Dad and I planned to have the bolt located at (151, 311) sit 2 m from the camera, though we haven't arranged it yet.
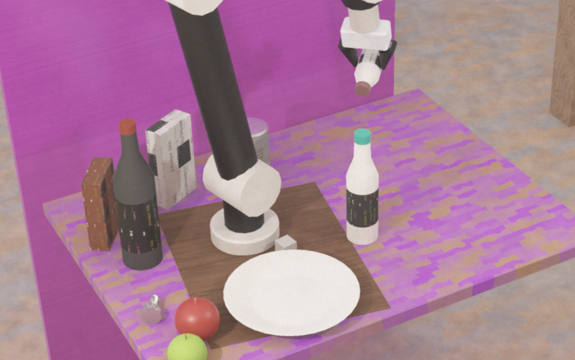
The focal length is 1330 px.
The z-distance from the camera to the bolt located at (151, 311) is 2.33 m.
